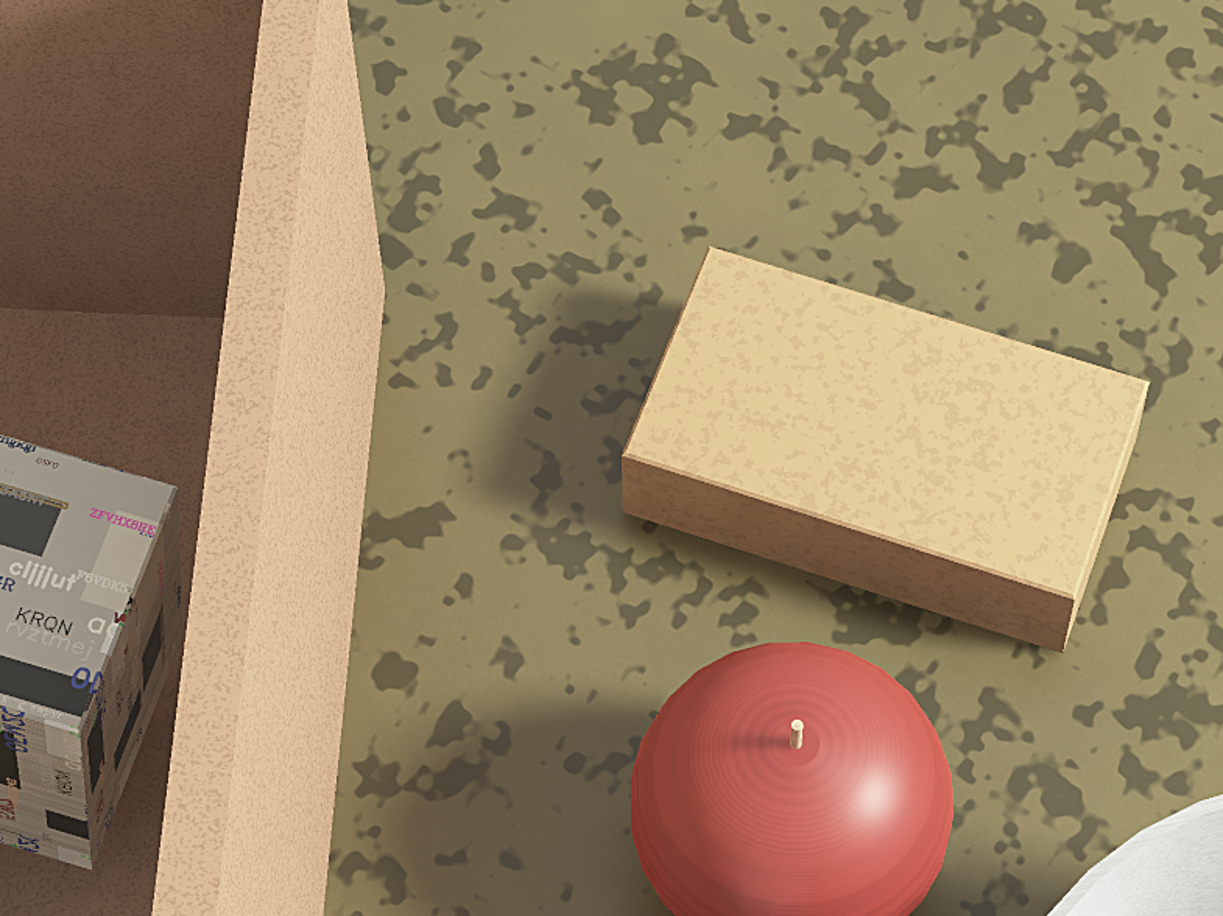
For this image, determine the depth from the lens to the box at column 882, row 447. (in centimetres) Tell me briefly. Its depth is about 90 centimetres.
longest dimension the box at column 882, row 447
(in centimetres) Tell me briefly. Estimated 11 centimetres.
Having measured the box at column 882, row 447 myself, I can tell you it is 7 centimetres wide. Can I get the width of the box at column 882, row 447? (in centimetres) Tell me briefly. 7 centimetres wide.
